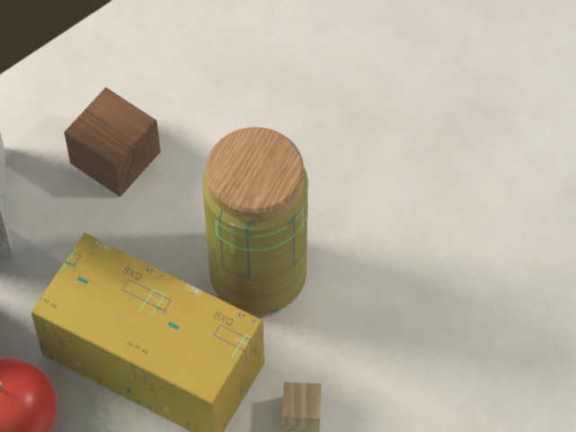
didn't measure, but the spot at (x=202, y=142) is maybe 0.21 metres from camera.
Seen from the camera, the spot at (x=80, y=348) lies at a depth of 1.29 metres.
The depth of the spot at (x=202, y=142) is 1.43 metres.
